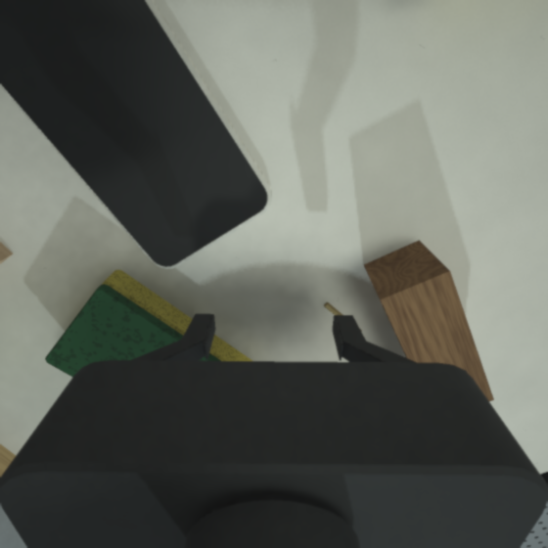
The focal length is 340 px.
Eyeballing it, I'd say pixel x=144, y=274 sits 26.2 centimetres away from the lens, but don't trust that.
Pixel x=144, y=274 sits 19.6 centimetres from the camera.
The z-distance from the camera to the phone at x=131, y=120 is 15.2 centimetres.
